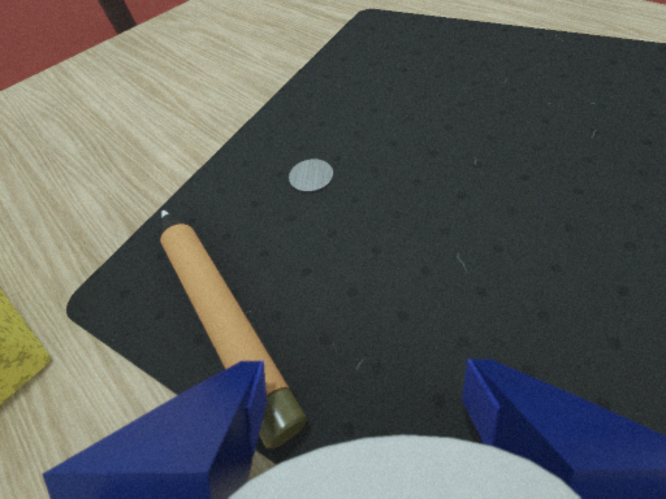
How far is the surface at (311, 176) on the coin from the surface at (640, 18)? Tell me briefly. 25 cm or so.
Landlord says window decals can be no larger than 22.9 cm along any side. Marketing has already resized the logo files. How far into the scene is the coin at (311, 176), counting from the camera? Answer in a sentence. Its depth is about 18.5 cm.
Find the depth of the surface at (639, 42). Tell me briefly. About 22.2 cm.
